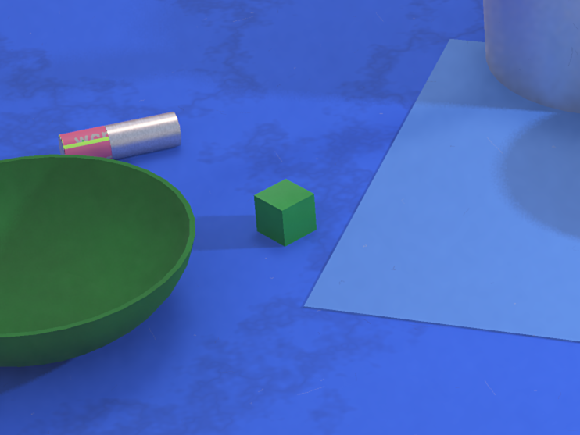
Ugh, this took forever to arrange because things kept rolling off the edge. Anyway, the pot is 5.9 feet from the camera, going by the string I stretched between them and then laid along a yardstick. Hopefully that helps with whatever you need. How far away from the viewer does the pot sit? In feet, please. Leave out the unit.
5.9
